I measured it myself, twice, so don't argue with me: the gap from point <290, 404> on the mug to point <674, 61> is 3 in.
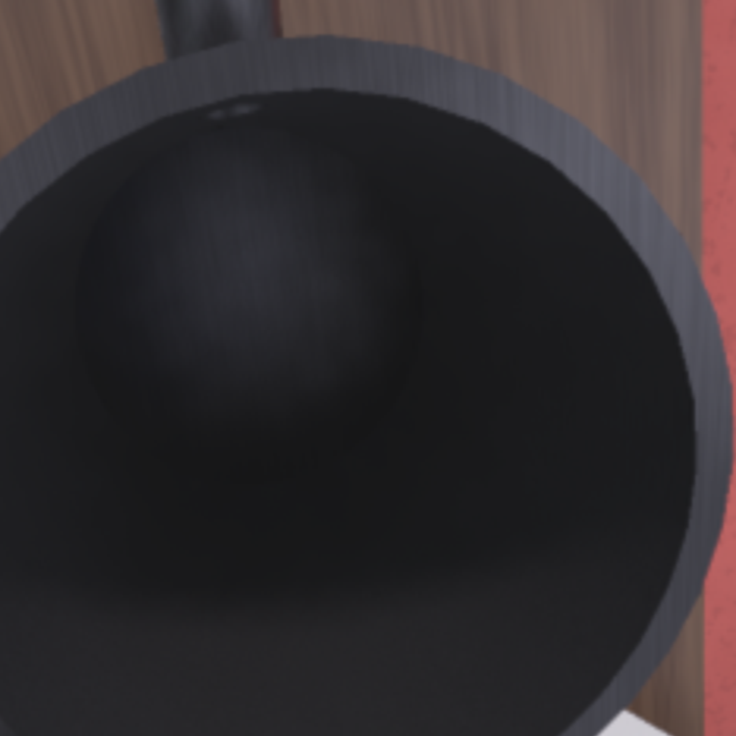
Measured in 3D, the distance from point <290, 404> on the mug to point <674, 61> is 3 in.
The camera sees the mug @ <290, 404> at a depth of 6 in.
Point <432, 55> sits 2 in from the camera.
